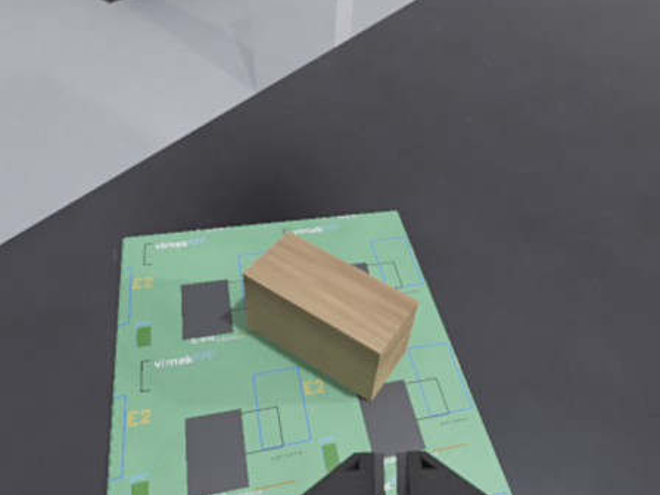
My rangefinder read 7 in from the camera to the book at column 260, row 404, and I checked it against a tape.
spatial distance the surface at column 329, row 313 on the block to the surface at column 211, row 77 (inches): 52
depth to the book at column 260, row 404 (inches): 7
